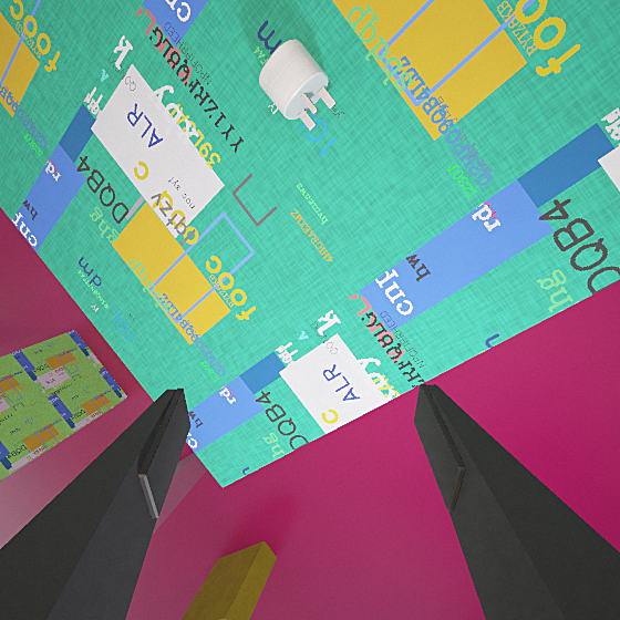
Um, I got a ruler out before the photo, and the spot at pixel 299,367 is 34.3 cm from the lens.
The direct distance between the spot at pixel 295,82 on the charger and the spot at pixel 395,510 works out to 137.7 cm.
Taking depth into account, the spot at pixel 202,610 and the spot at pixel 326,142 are 173.1 cm apart.
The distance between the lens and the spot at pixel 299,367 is 34.3 cm.
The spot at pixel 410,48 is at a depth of 24.4 cm.
